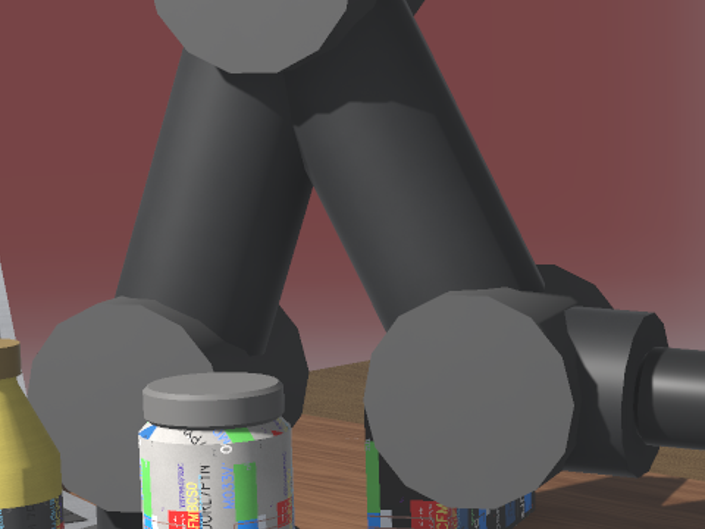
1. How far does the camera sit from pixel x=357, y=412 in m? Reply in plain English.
About 6.91 meters.
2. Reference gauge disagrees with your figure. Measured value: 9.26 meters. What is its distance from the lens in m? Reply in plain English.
It's 9.26 meters, as stated.
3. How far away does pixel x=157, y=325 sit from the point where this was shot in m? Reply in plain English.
Depth: 1.68 meters.
